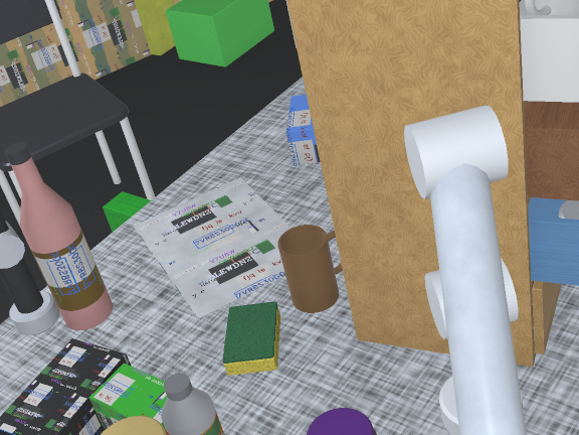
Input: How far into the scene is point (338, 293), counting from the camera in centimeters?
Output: 126.1 centimeters
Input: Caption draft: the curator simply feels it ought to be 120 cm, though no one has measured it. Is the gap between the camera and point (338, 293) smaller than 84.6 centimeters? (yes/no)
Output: No
